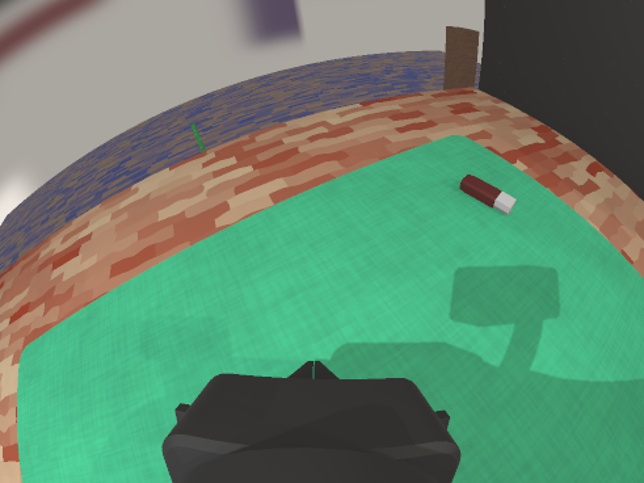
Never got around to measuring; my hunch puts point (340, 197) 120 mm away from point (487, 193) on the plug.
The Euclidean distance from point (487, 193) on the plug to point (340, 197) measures 127 mm.
